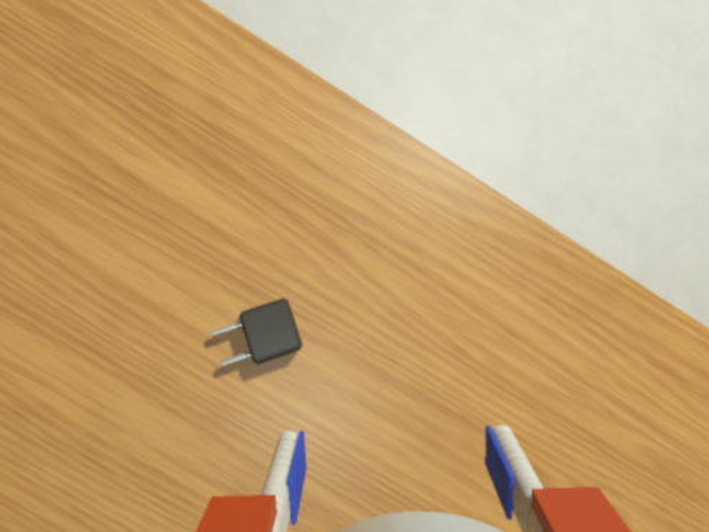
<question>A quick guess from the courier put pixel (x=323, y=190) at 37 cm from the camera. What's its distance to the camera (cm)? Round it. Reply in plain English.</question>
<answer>It's roughly 31 cm from the lens.</answer>
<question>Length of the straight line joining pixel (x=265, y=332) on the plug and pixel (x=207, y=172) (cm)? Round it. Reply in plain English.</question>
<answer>Roughly 11 cm in a straight line.</answer>
